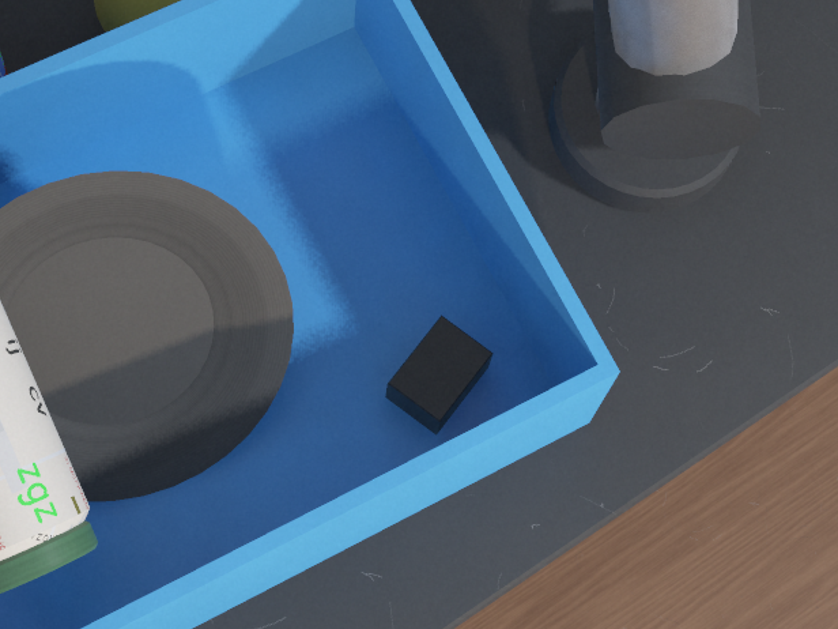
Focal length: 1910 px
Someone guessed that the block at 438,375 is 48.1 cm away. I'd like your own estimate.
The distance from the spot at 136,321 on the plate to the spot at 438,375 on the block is 17.4 cm.
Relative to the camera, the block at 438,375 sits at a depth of 110.3 cm.
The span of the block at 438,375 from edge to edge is 4 cm.
